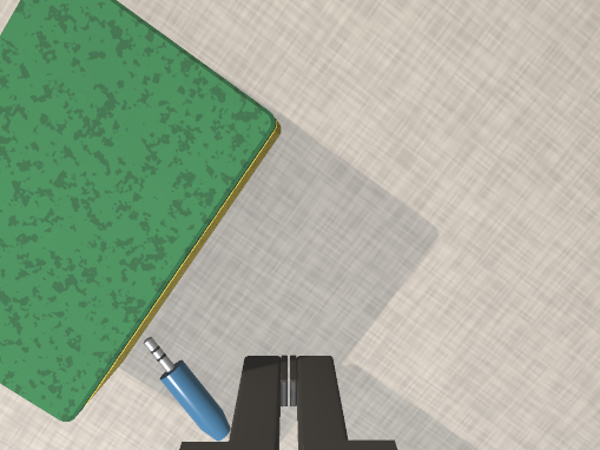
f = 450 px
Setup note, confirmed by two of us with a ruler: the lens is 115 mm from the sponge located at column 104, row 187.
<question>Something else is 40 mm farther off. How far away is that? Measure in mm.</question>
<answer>155</answer>
